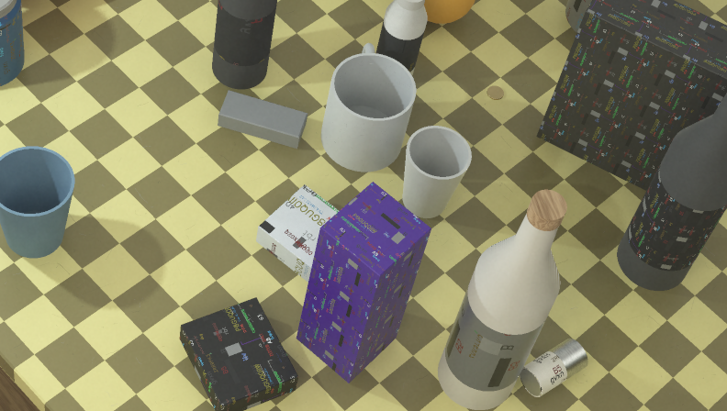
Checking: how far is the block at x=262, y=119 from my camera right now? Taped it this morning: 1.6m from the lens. 1.6m
